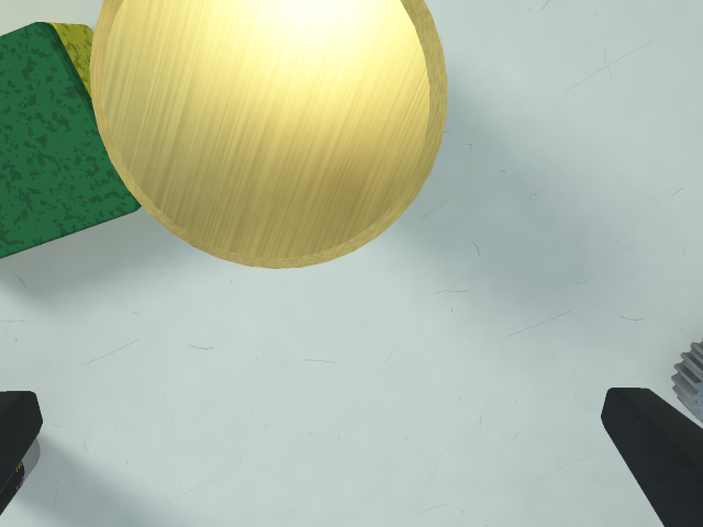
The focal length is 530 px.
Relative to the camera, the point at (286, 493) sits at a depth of 29.2 centimeters.
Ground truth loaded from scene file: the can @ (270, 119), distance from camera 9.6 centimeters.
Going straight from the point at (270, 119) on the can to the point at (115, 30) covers 2.9 centimeters.
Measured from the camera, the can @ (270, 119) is 9.6 centimeters away.
